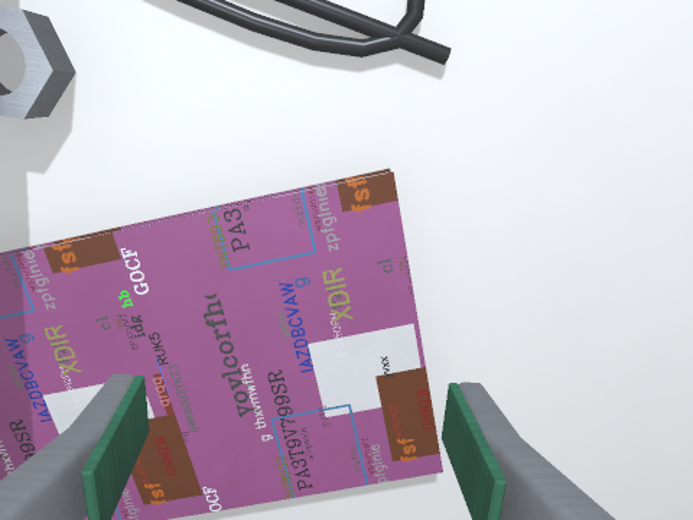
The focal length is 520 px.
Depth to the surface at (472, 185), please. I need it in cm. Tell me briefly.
The depth is 22.9 centimetres.
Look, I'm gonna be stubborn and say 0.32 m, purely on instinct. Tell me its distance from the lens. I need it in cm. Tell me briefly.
22.9 centimetres or so.
